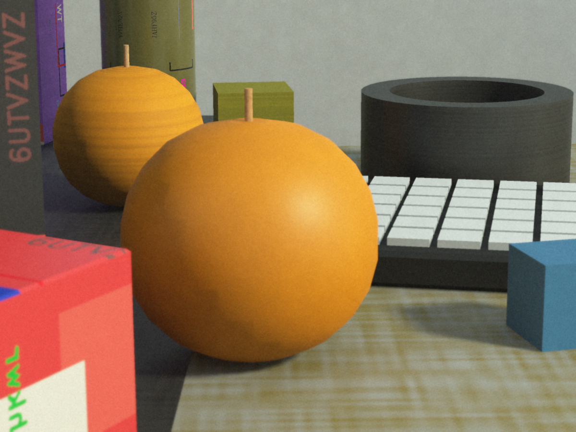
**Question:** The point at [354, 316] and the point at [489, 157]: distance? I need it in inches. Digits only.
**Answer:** 7

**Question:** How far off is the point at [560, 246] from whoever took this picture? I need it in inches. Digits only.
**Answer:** 18.1

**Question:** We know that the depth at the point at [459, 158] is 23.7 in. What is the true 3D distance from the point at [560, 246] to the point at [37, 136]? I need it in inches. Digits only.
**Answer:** 6.6

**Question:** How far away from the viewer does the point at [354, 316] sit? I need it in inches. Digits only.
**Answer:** 18

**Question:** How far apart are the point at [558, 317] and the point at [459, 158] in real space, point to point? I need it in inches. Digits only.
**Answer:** 7.5

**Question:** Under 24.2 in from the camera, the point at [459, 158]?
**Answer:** yes

